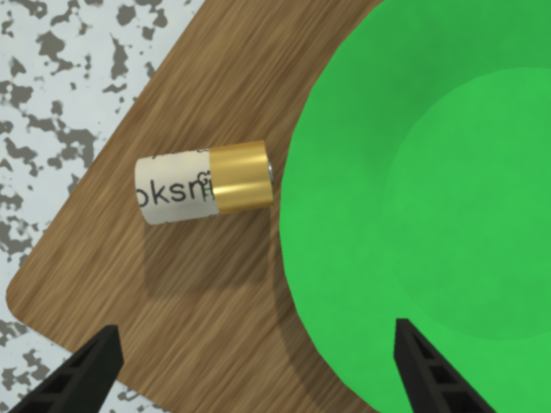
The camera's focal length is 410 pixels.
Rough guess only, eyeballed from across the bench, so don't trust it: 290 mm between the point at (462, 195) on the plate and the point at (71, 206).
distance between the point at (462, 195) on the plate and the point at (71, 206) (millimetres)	210
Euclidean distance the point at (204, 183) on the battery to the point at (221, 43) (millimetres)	76
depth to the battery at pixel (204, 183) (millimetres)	189
